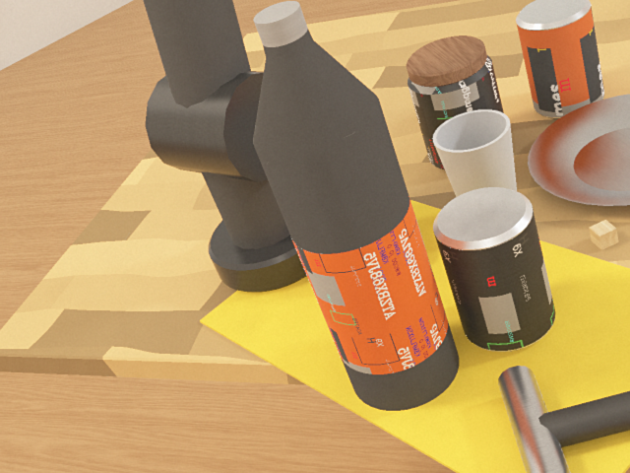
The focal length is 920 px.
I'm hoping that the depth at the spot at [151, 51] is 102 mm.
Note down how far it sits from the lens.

3390 mm

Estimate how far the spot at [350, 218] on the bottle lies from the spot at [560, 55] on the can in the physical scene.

420 mm

